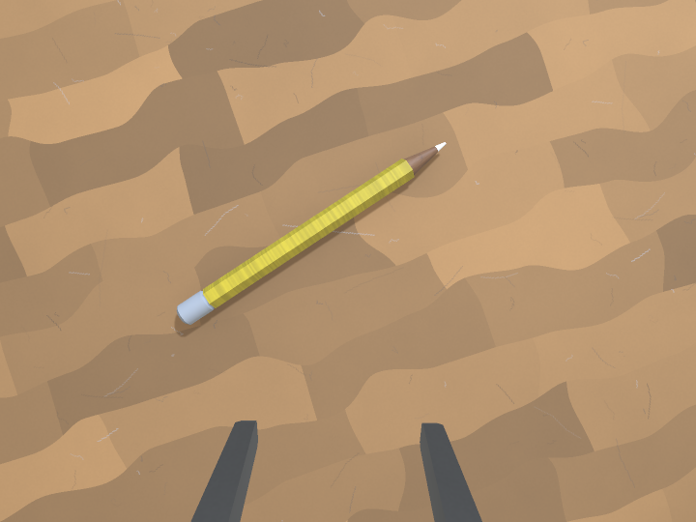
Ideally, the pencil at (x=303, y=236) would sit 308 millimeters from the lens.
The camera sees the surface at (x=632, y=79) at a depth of 166 millimeters.
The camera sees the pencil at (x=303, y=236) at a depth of 154 millimeters.
